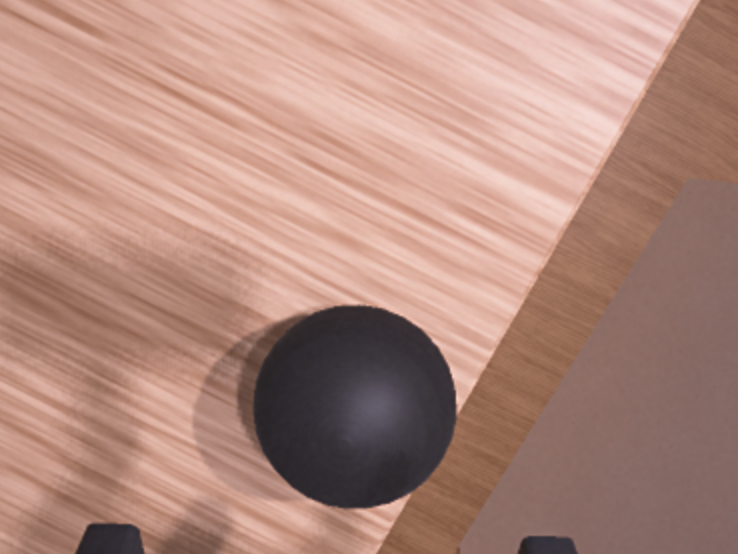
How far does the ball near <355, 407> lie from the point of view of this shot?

around 18.8 centimetres

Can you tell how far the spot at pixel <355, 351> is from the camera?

around 19.4 centimetres

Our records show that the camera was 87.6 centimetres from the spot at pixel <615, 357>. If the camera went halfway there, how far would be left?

43.8 centimetres

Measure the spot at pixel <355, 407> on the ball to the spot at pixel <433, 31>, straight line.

around 11.8 centimetres

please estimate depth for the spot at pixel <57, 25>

around 23.7 centimetres

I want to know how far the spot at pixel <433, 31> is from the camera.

around 22.9 centimetres

